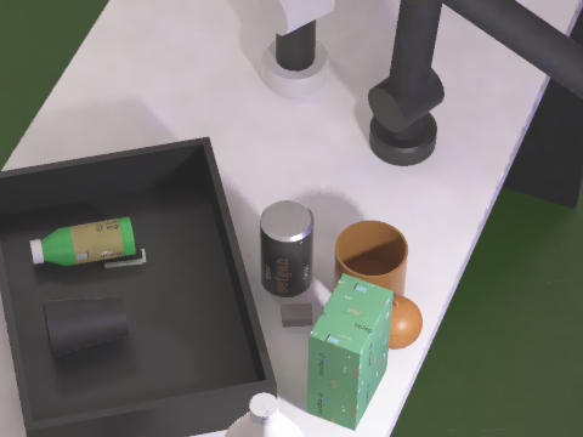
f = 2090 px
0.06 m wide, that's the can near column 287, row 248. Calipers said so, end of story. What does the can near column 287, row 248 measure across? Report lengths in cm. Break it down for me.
Physical span = 6.0 cm (as stated)
No estimate is needed, so the answer is 6.0 cm.
